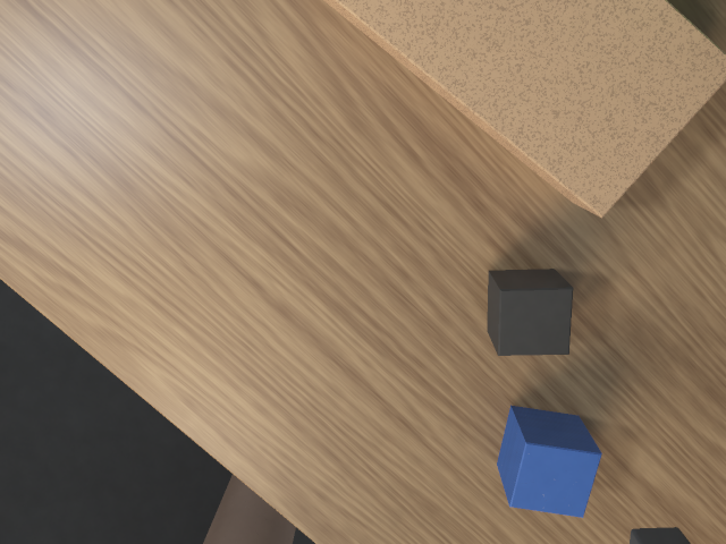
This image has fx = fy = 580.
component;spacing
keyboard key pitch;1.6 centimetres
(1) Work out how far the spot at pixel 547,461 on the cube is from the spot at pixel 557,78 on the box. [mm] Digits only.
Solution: 179
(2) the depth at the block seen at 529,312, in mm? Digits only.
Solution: 269
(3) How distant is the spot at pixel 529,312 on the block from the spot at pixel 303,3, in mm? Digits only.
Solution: 176
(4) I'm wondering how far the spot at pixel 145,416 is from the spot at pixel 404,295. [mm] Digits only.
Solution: 630
